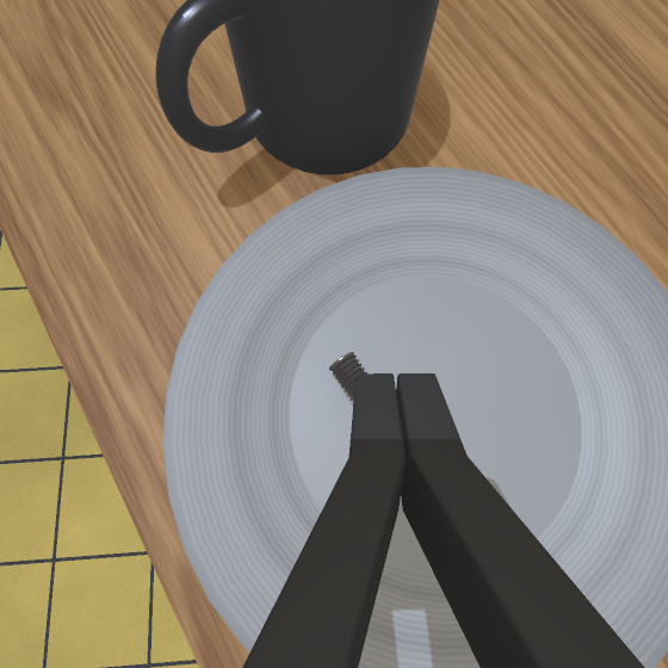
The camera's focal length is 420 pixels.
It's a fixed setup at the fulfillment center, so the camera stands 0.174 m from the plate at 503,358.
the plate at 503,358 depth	0.174 m
